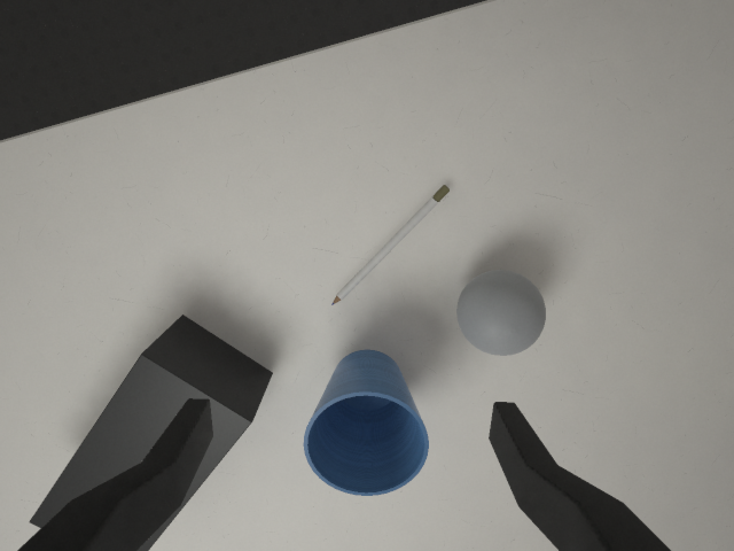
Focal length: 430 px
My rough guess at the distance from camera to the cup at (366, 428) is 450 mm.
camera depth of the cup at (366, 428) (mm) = 382
